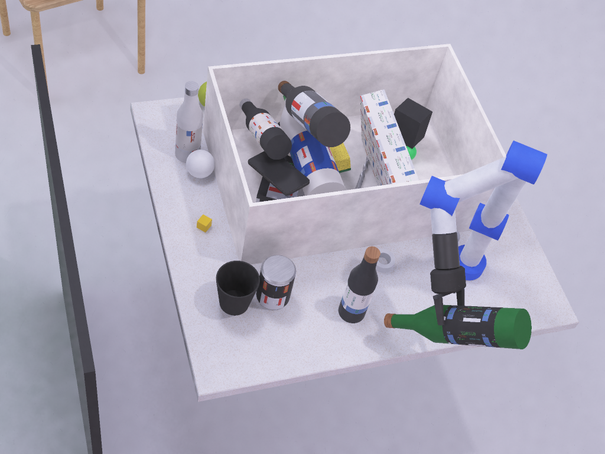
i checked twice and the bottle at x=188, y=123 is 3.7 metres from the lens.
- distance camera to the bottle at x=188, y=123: 3.7 metres
